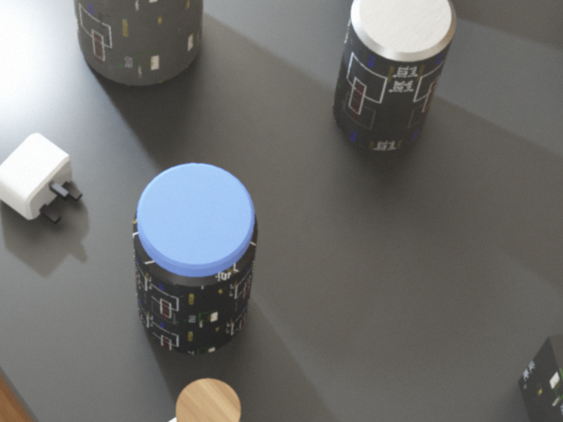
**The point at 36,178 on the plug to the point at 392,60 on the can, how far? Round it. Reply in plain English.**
Around 10 inches, point to point.

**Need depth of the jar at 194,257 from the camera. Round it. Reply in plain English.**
30 inches, roughly.

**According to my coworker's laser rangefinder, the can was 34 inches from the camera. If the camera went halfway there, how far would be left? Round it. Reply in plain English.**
That comes to 17 inches.

